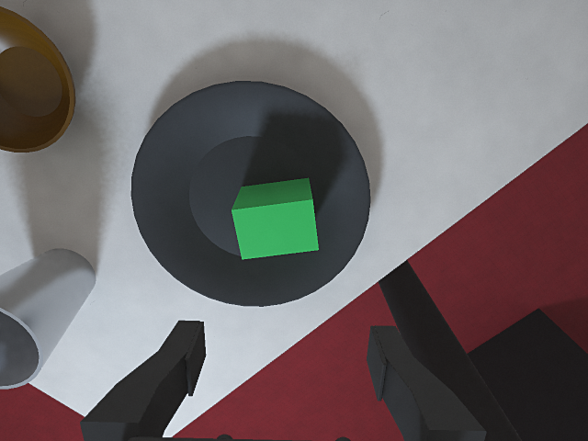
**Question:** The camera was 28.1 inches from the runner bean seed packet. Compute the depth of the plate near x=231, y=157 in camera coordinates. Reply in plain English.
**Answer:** That's 11.9 inches.

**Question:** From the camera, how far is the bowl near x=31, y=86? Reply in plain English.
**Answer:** Depth: 11 inches.

